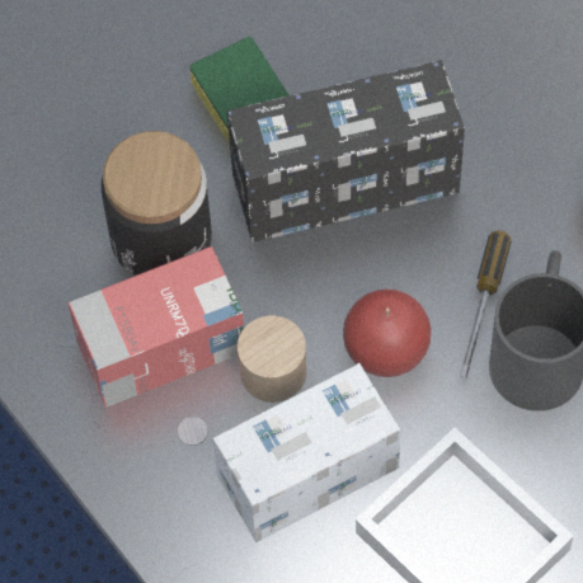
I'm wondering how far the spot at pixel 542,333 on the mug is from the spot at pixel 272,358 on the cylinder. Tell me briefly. Roughly 0.22 meters.
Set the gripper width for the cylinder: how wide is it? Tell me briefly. 0.05 meters or so.
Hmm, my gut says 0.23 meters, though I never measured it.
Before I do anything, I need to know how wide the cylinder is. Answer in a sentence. It measures about 0.05 meters.
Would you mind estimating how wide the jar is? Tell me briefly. The jar: about 0.08 meters.
